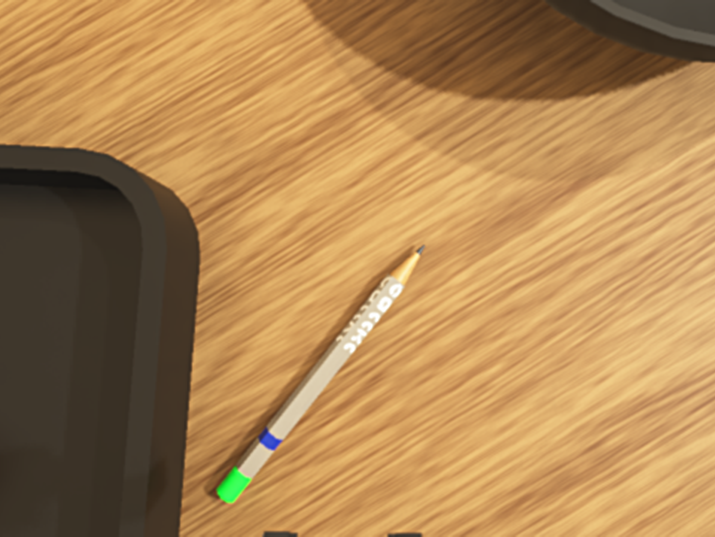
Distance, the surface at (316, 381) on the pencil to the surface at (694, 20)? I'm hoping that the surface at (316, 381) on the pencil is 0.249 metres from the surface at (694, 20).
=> approx. 0.185 metres
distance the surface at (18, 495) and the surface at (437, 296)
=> approx. 0.167 metres
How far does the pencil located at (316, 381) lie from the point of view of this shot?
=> approx. 0.209 metres
